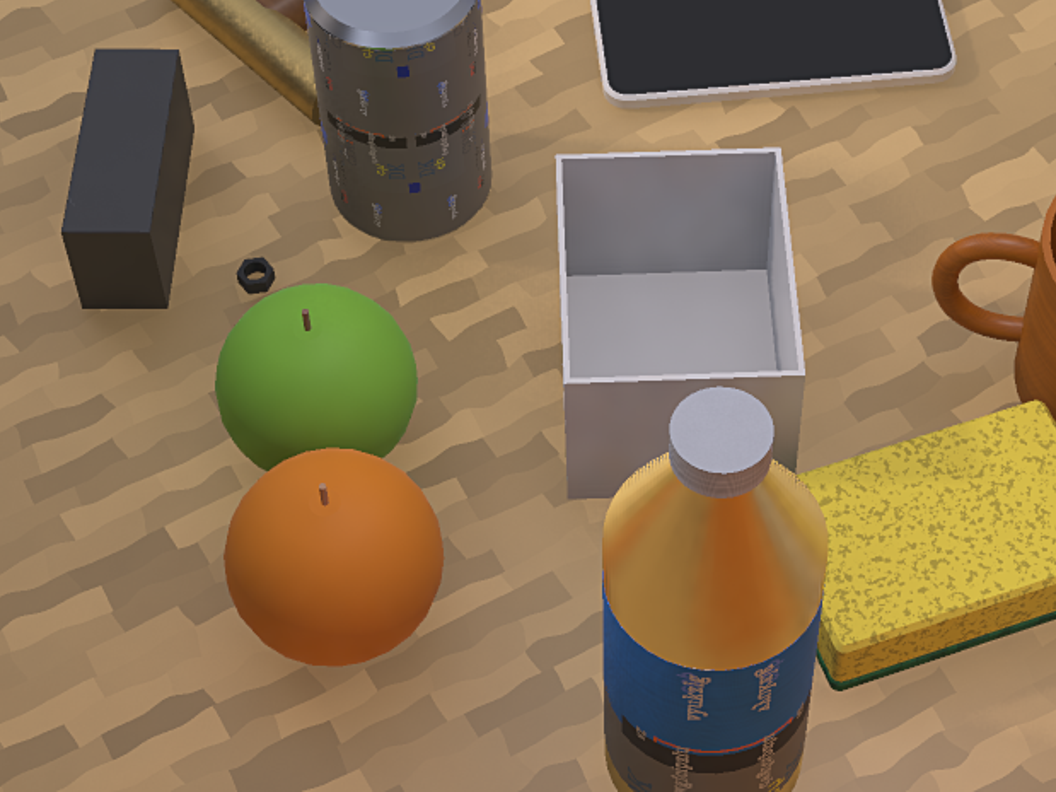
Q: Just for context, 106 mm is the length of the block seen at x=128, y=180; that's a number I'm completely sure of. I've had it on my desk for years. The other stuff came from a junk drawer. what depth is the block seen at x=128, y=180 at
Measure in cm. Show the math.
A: Real size ≈ 10.6 cm (given)
Endpoints: (109, 308), (147, 50)
Size in the image = √((147 − 109)² + (308 − 50)²) = 261 px
Focal length ≈ 2520 px
Depth = focal length × real size ÷ size in the image = 2520 × 10.6 ÷ 261 = 102.3 cm
